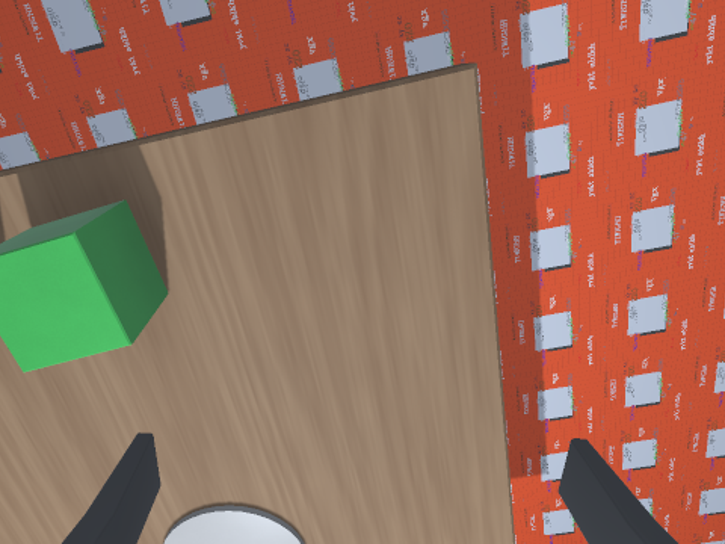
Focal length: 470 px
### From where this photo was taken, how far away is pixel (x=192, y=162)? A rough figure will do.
21 centimeters.

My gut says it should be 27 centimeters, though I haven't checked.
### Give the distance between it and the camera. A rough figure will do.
21 centimeters.

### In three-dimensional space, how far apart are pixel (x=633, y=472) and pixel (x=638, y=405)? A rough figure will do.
22 centimeters.

